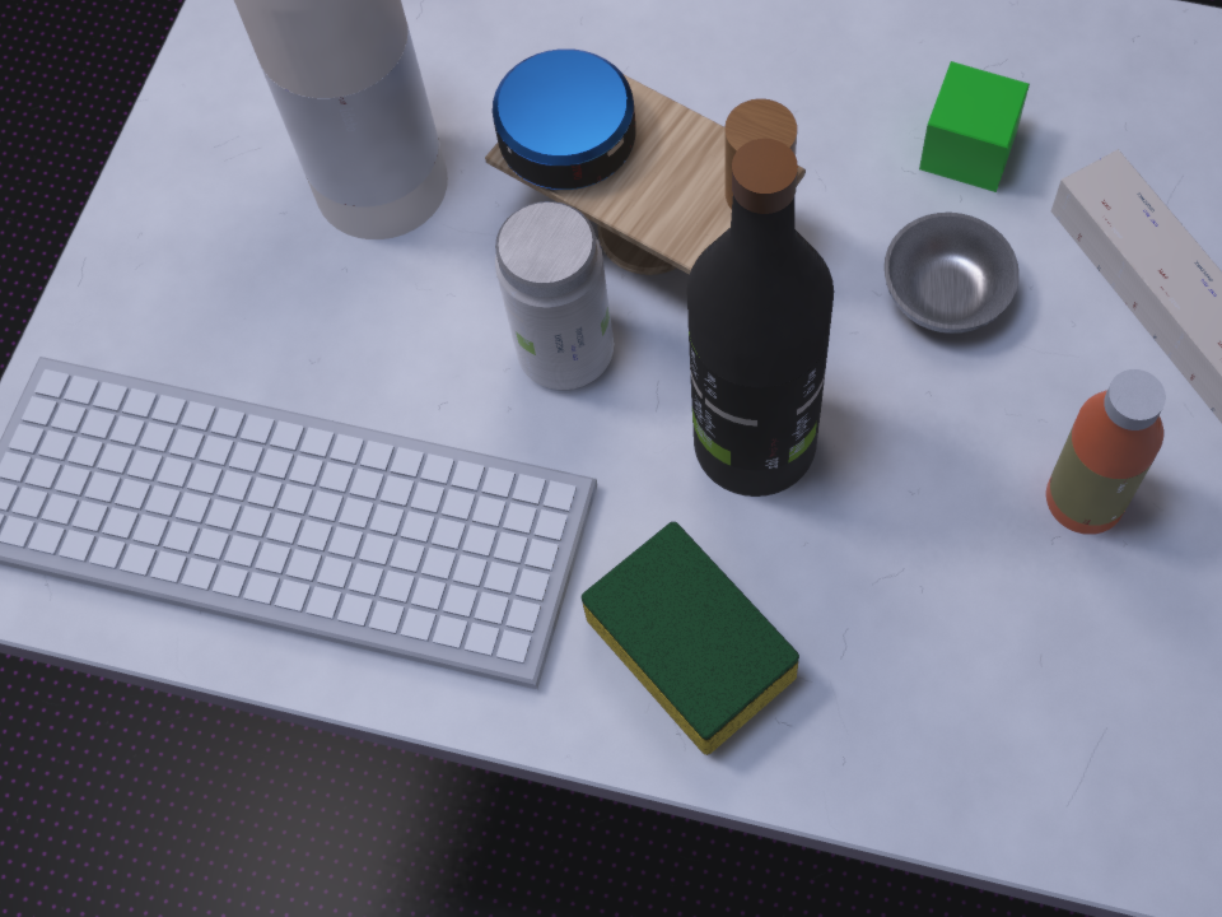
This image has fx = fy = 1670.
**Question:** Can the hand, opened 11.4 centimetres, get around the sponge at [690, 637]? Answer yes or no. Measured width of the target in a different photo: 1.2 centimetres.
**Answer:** yes

